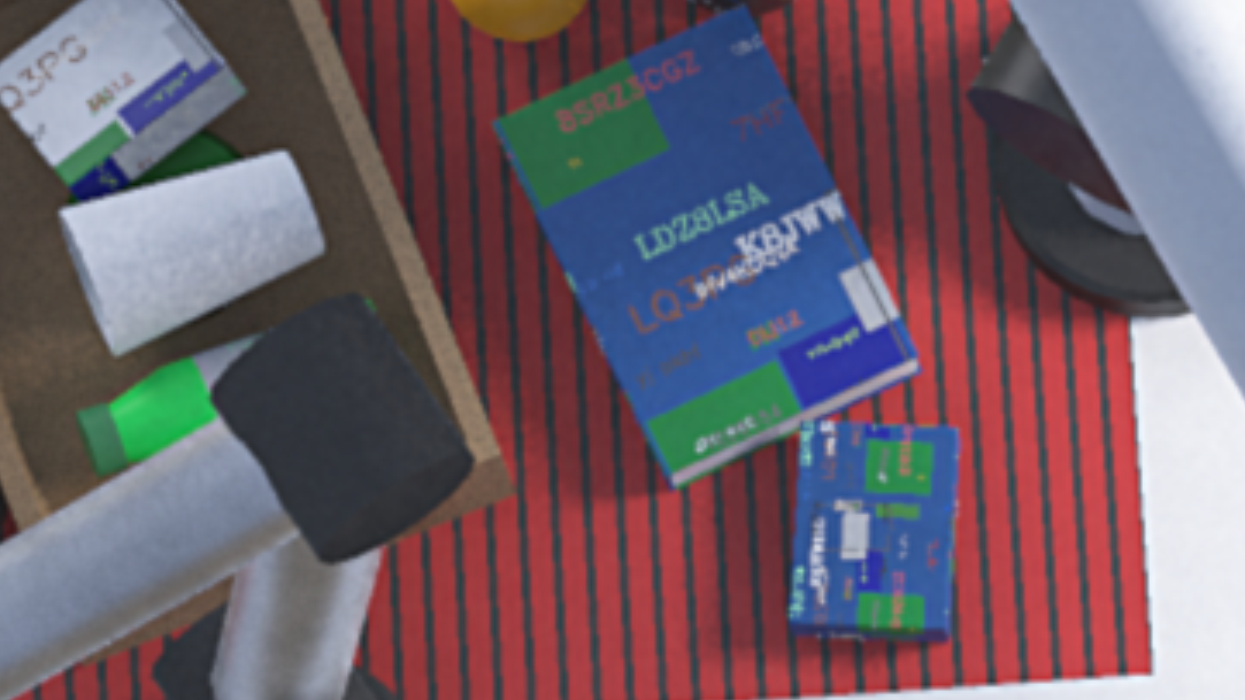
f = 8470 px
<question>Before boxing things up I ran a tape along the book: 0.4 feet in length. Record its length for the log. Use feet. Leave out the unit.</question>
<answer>0.4</answer>
